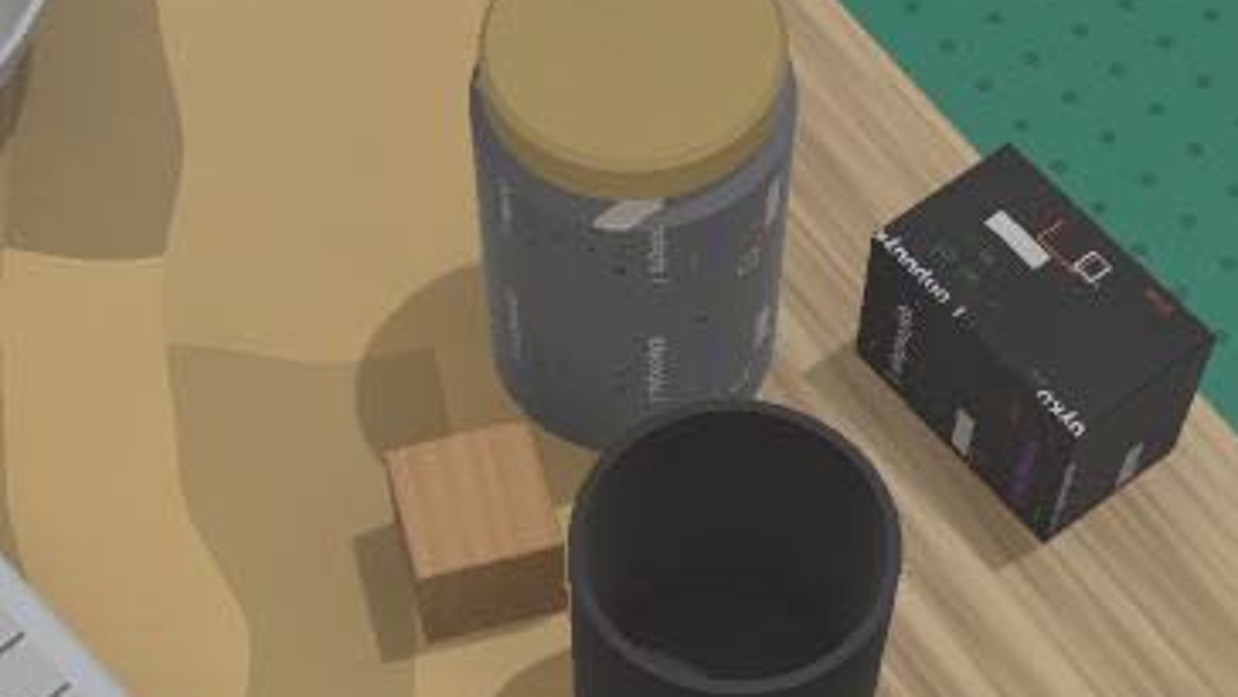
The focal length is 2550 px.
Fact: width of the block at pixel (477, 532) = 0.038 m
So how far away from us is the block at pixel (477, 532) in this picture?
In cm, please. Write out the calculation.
Physical span = 3.8 cm, as given
Edges: (402, 549), (554, 511)
Apparent span = √((554 - 402)² + (549 - 511)²) = 157 px
Depth = focal length × physical span / apparent span = 2550 × 3.8 / 157 = 61.7 cm
